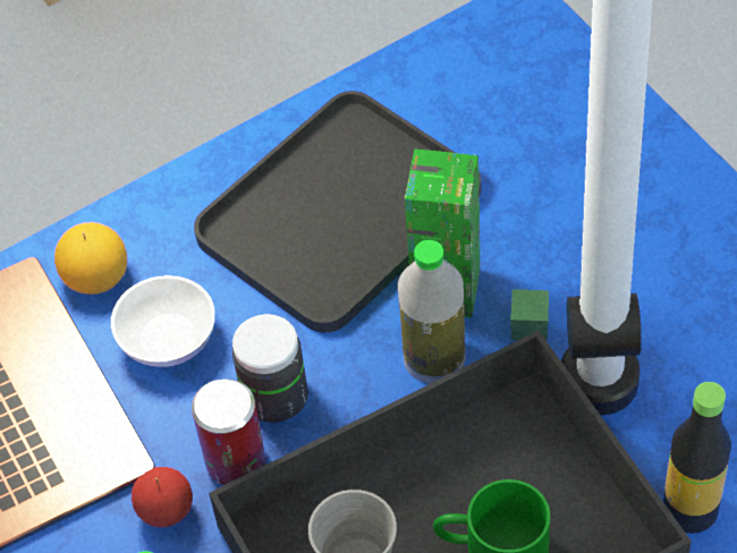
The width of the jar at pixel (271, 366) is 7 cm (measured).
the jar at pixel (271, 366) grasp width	7 cm
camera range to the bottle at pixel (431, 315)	198 cm
